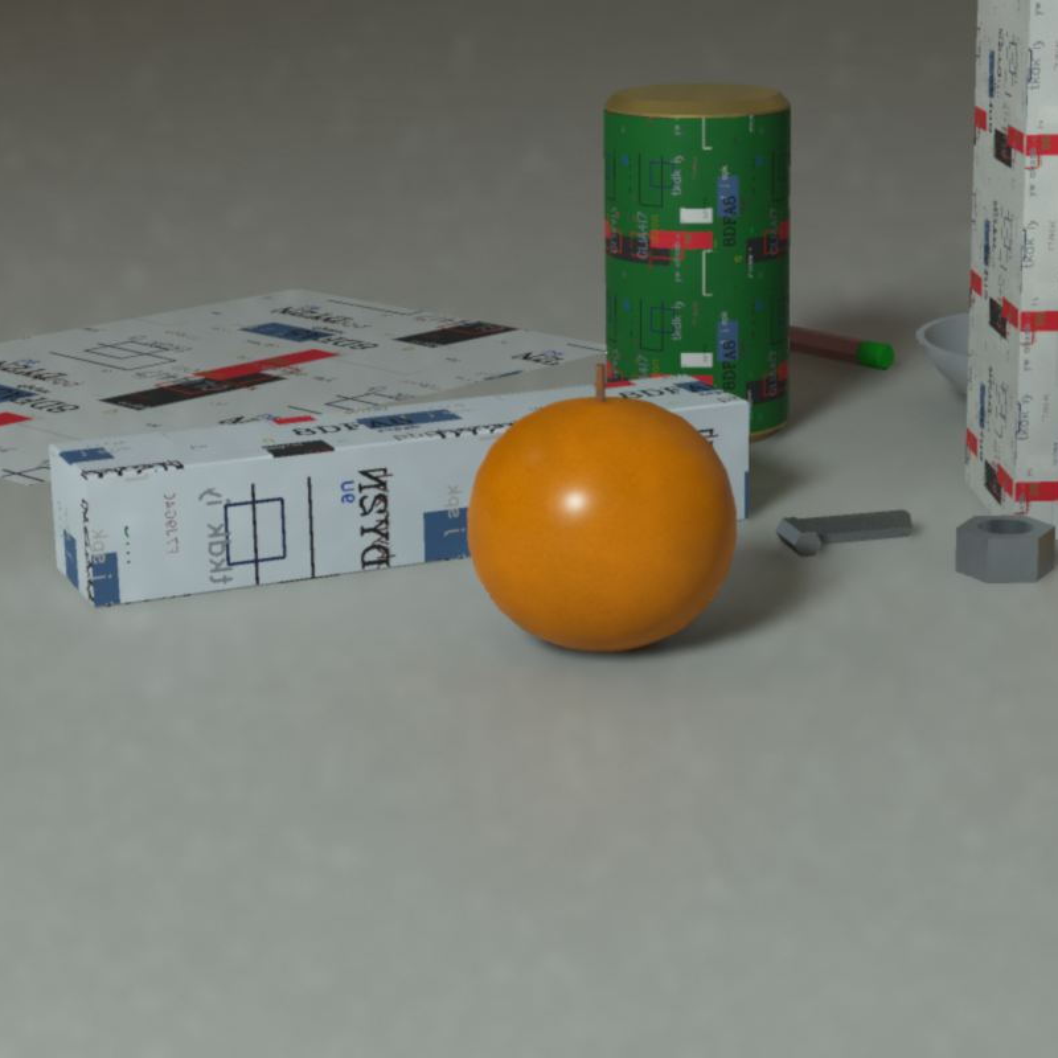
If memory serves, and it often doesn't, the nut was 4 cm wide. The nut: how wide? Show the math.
Depth ≈ 79.2 cm
Opposite edges: (956, 548), (1054, 548)
Span in the image = 1054 - 956 = 98 px
Focal length ≈ 2680 px
True span = depth * span in the image / focal length = 79.2 * 98 / 2680 = 2.9 cm
